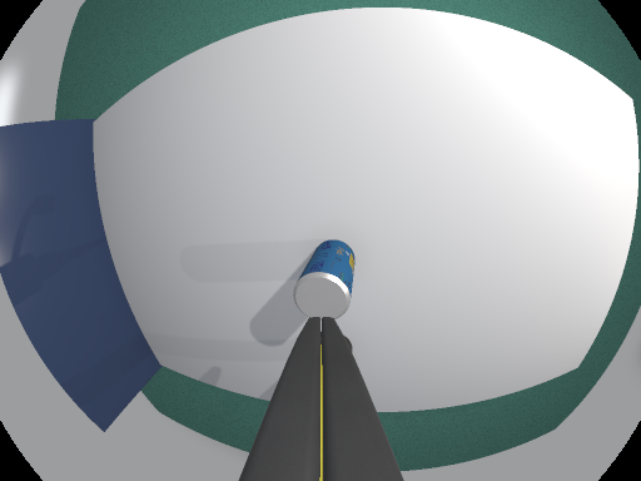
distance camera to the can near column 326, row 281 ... 24 centimetres
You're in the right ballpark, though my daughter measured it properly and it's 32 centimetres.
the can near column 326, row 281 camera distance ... 32 centimetres
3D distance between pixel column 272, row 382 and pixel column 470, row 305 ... 66 centimetres
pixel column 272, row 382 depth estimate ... 67 centimetres
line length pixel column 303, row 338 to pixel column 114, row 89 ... 353 centimetres
